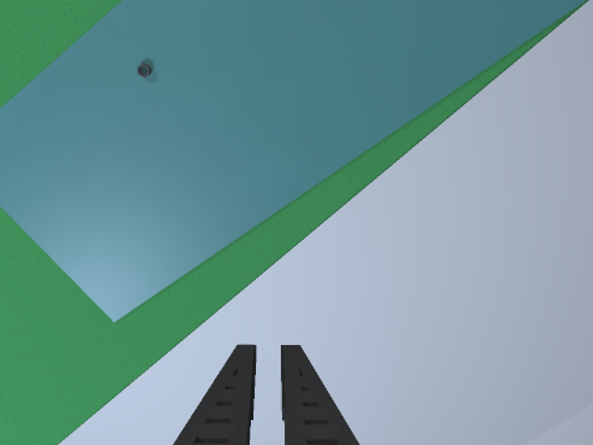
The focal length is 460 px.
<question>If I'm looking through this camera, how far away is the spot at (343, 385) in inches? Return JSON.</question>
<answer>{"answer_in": 60.5}</answer>
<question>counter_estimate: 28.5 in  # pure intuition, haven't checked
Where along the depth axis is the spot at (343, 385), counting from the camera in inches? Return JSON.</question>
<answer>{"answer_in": 60.5}</answer>
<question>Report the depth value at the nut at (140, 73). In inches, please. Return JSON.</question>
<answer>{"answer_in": 14.5}</answer>
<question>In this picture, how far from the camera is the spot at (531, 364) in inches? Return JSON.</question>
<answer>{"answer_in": 59.9}</answer>
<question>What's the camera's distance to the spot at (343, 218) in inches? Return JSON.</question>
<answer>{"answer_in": 52}</answer>
